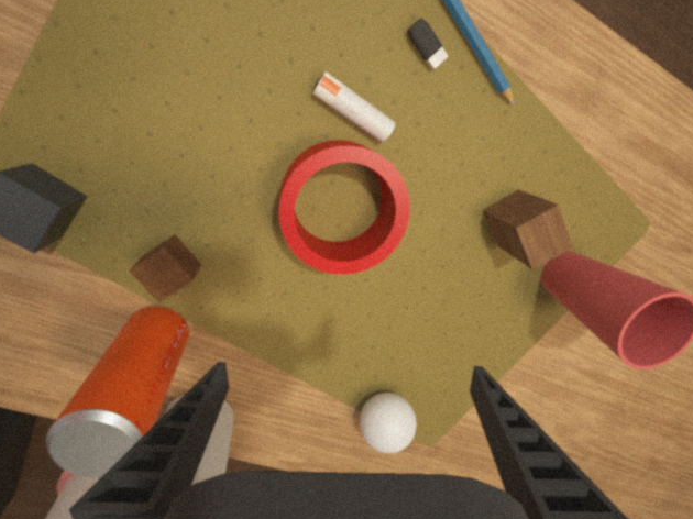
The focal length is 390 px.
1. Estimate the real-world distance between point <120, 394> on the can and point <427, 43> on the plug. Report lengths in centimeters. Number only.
31.7
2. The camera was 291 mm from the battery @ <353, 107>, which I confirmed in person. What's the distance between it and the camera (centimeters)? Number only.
29.1
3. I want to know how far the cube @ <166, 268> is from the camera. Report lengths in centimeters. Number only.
30.1
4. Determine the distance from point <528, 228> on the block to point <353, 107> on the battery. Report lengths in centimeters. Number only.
16.4
